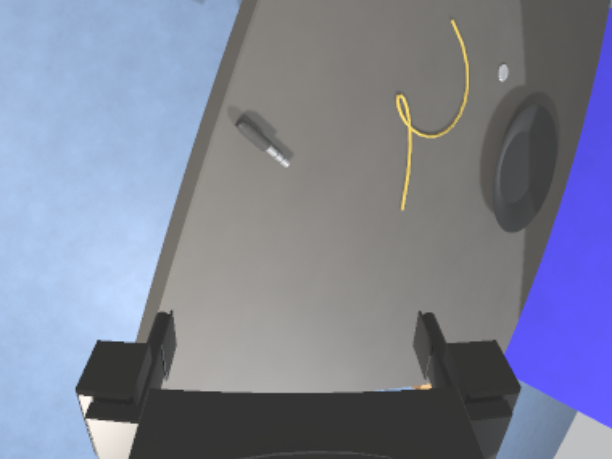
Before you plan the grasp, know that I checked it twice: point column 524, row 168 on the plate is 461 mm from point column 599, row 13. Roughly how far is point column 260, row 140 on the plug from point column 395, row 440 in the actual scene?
Around 456 mm

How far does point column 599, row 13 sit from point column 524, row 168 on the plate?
461 mm

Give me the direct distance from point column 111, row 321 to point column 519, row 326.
Around 1183 mm

